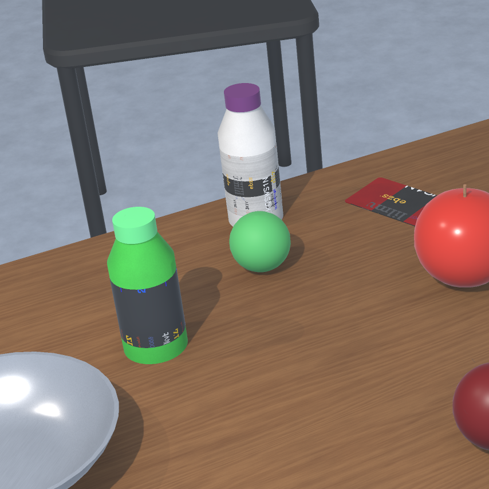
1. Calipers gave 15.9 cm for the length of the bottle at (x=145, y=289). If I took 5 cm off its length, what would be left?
10.9 cm
